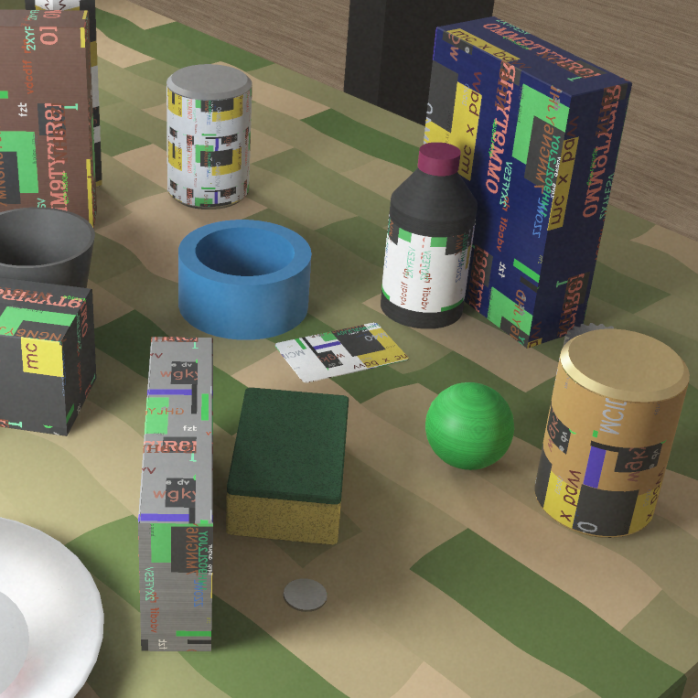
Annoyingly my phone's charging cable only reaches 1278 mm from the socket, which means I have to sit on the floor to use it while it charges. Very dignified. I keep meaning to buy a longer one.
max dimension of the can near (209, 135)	125 mm
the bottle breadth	63 mm
